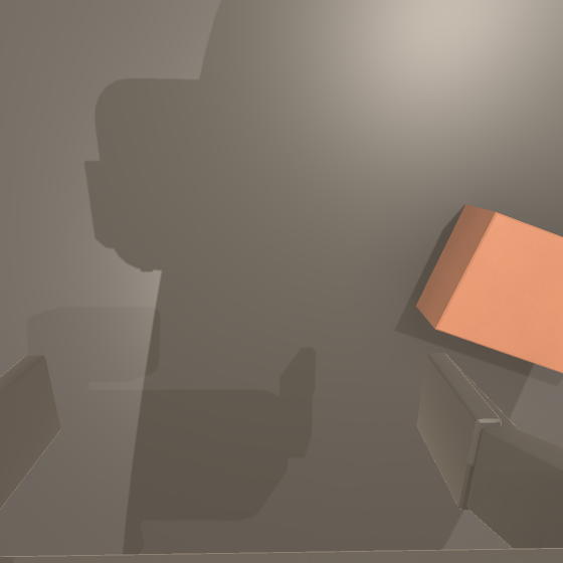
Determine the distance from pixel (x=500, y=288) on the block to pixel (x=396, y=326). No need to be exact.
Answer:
Approx. 5 cm
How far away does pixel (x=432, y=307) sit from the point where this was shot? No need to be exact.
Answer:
Approx. 17 cm
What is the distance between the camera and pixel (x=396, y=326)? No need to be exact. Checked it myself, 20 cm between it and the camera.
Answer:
20 cm
